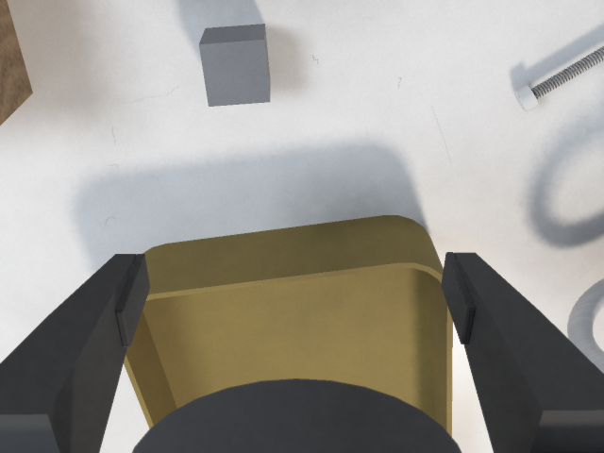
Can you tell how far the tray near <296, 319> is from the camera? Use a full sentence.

The camera is separated from the tray near <296, 319> by 283mm.

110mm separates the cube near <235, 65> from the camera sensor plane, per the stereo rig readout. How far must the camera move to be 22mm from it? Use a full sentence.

It works out to 88mm.

